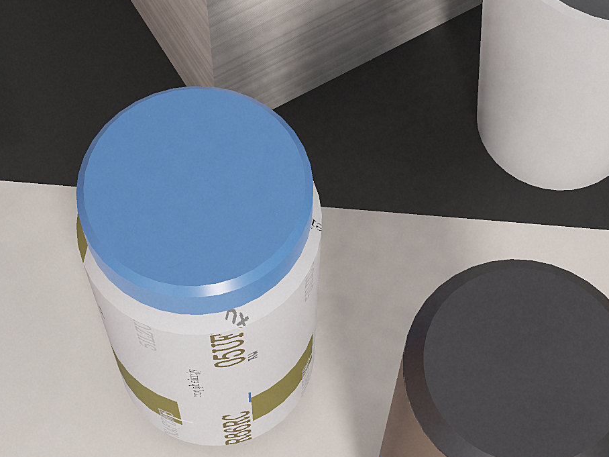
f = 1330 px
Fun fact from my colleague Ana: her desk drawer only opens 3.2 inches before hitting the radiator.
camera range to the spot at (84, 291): 17.3 inches
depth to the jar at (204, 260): 12.2 inches
